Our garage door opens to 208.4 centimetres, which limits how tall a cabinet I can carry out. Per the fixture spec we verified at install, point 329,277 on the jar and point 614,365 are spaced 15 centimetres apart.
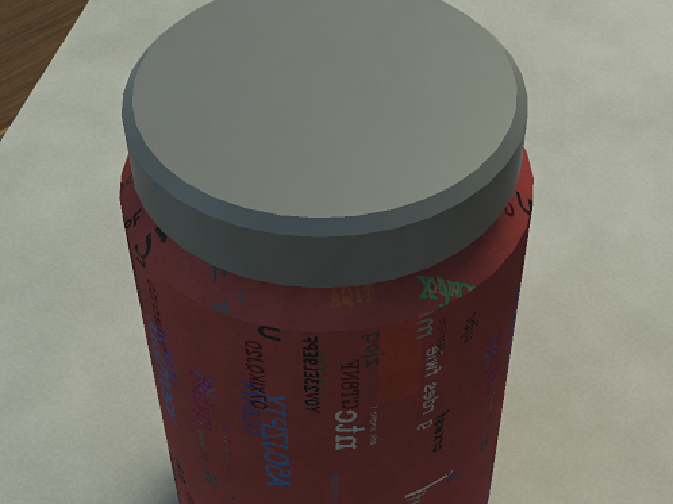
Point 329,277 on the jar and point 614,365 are 15 centimetres apart.
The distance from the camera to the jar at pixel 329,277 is 18.5 centimetres.
